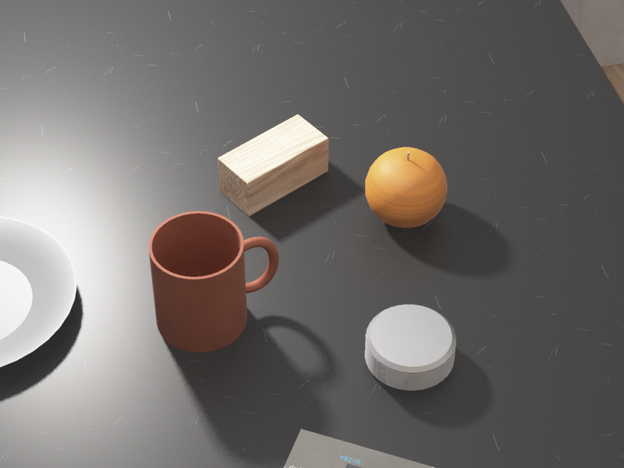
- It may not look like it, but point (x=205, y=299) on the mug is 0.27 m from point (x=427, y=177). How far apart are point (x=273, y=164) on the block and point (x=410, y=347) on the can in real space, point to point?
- Straight-line distance, point (x=273, y=164) on the block to point (x=410, y=347) on the can: 0.27 m.
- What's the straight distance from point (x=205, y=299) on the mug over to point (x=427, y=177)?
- The vector from point (x=205, y=299) on the mug to point (x=427, y=177) has a length of 0.27 m.
